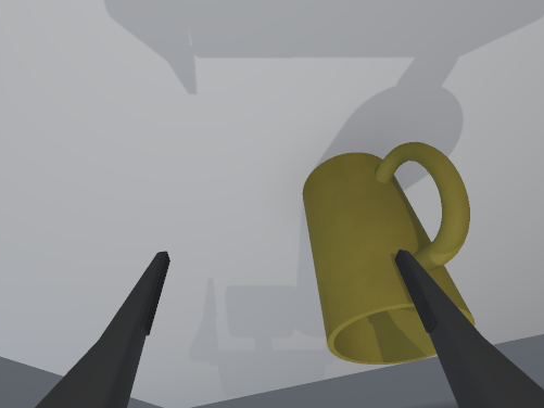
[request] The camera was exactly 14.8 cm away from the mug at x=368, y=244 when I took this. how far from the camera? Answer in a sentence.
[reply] I'll go with the given 14.8 cm.
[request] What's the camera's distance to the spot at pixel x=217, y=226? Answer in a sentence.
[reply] It's 24.9 cm away.
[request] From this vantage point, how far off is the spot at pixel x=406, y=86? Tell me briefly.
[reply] 17.6 cm.
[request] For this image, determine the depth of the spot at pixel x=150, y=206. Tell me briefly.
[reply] Depth: 23.2 cm.
